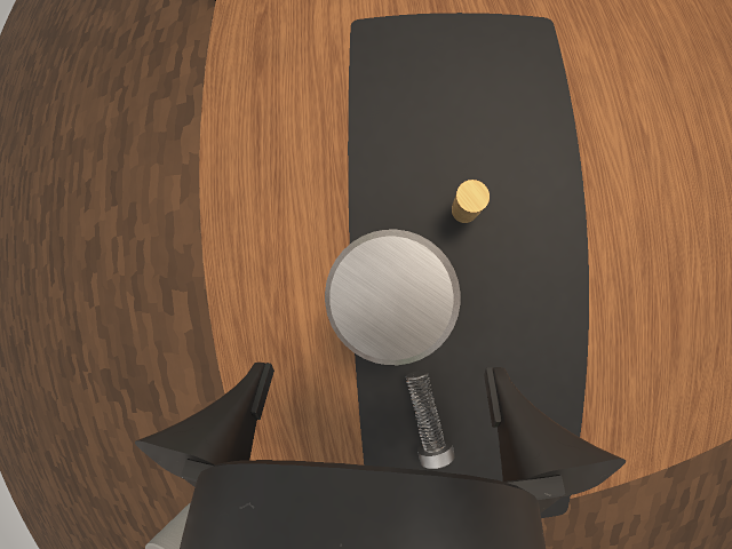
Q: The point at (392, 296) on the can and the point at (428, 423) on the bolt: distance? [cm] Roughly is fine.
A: 14 cm
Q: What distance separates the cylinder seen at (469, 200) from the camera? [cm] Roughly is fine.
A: 22 cm
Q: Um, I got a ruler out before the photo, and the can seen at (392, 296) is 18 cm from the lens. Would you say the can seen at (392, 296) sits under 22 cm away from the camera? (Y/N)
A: Y
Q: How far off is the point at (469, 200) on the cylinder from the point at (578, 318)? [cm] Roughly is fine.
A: 15 cm
